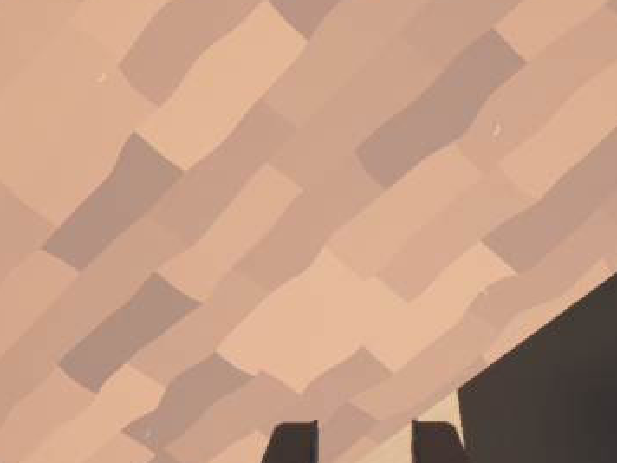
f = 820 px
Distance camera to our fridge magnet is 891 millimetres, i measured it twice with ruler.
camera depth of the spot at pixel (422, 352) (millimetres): 279
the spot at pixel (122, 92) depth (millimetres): 233
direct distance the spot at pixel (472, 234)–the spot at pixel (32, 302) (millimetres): 143
